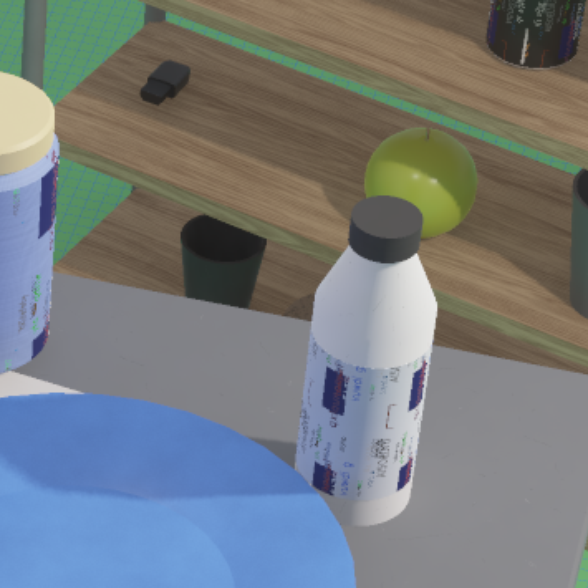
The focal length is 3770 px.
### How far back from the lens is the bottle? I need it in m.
1.6

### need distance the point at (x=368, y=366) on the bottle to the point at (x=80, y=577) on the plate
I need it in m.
0.15

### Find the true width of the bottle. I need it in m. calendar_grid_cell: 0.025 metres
0.05

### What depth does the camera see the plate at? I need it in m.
1.62

